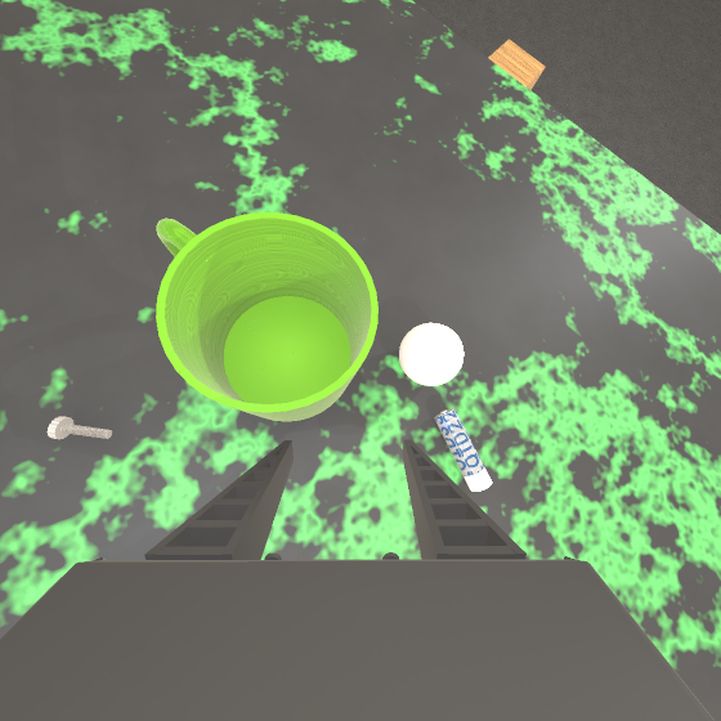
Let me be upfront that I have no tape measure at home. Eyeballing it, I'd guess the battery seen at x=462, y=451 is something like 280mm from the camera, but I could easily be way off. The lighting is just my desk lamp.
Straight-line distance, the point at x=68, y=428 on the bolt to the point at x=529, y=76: 1530mm.
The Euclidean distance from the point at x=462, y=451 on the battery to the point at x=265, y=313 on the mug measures 153mm.
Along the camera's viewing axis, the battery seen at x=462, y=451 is 185mm out.
